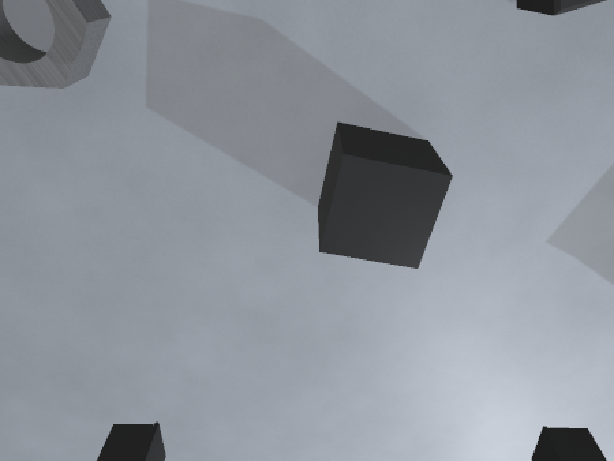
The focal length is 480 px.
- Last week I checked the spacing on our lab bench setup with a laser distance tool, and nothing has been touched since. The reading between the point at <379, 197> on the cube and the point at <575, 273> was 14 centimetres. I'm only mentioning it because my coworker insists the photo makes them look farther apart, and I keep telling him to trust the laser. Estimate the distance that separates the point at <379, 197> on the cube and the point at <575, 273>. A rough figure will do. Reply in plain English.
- You said it's 14 centimetres.
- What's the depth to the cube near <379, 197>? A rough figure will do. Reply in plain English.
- 19 centimetres from the camera.
